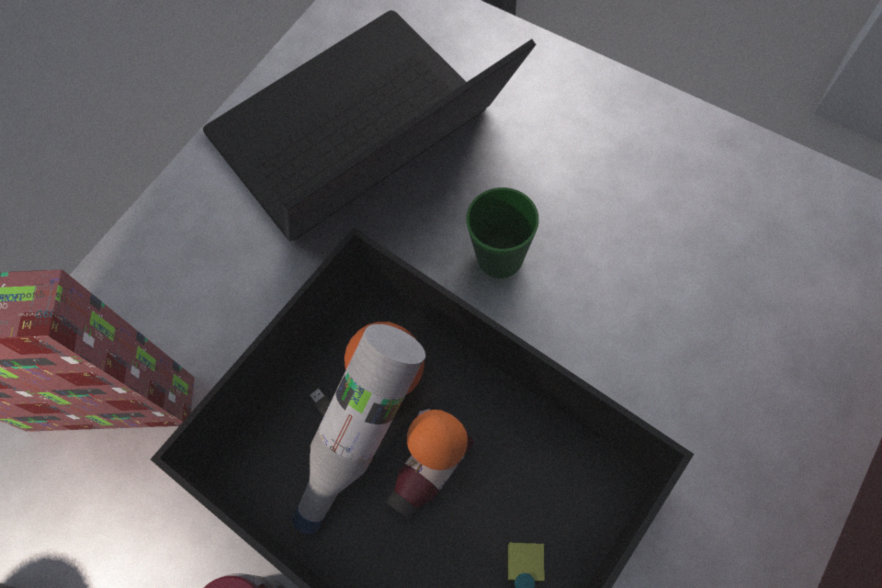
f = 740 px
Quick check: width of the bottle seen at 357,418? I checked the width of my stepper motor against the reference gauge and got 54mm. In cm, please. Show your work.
Distance from the camera ≈ 69.5 cm
Opposite edges: (324, 417), (379, 445)
Size in pixels = √((379 − 324)² + (445 − 417)²) = 62 px
Real size = distance from the camera × size in pixels / focal length = 69.5 × 62 / 740 = 5.8 cm
